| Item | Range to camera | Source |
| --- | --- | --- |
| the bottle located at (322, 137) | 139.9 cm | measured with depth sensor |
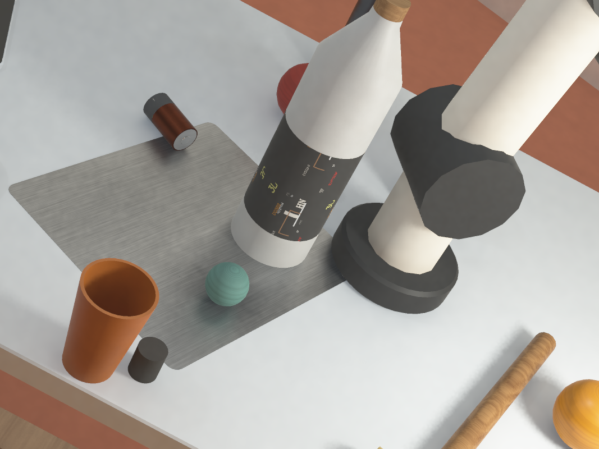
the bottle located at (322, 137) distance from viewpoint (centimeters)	139.9
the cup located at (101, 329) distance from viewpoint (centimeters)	120.1
